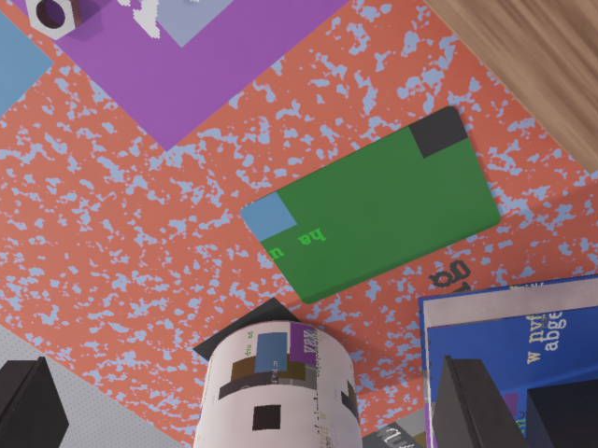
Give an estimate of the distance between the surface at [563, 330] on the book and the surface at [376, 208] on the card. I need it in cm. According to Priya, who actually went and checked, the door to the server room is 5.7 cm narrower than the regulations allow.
9
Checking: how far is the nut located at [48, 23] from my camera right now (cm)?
15.8
